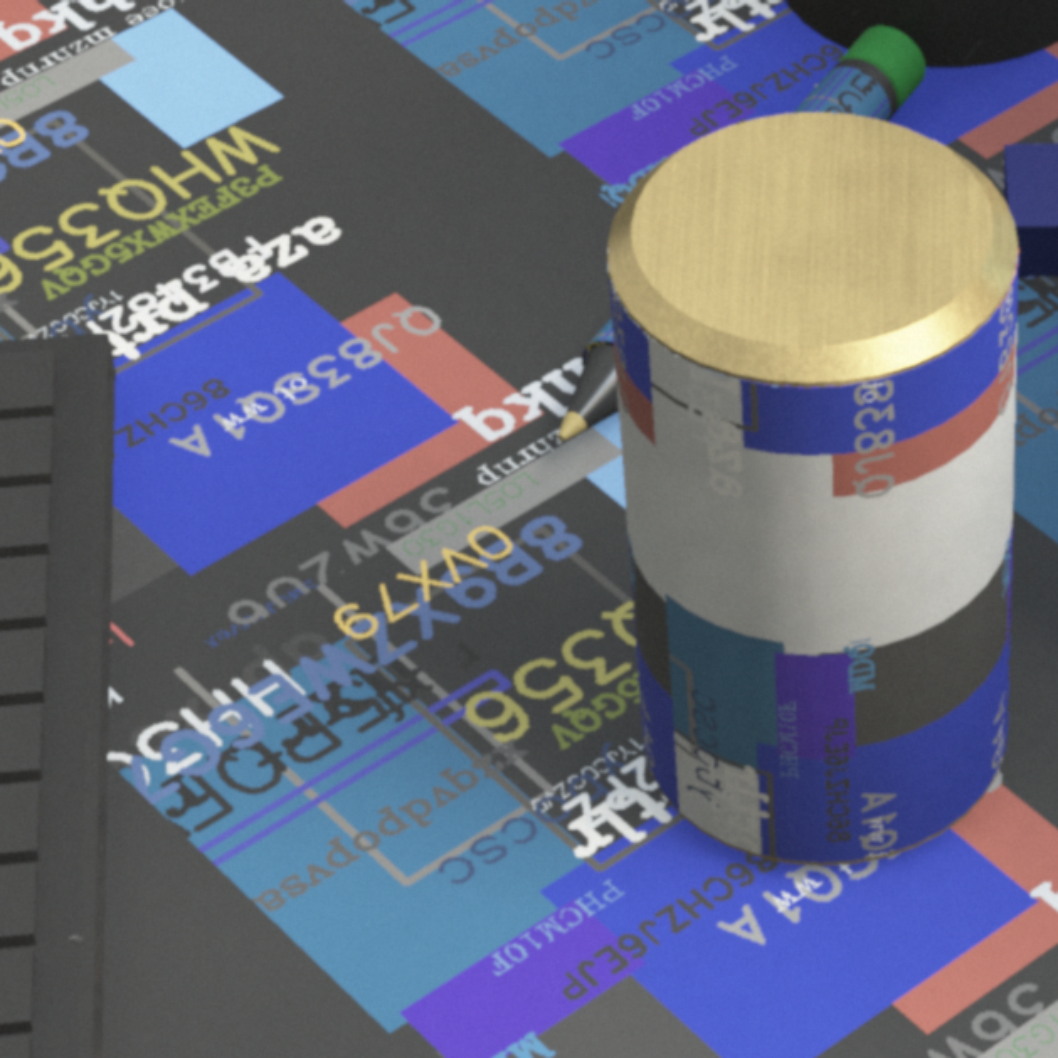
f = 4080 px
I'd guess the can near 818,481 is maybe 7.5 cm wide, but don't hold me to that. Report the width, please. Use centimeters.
6.4
